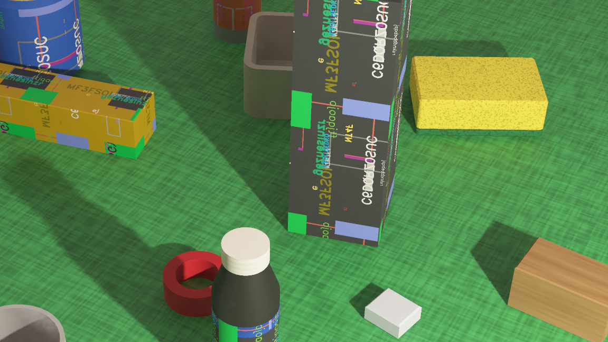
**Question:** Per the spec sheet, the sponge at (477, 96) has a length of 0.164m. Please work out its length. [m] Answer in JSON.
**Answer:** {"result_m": 0.164}

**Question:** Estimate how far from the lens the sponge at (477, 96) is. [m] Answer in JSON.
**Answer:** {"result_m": 1.378}

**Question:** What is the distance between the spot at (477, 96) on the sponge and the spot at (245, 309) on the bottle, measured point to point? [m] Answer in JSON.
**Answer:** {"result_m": 0.515}

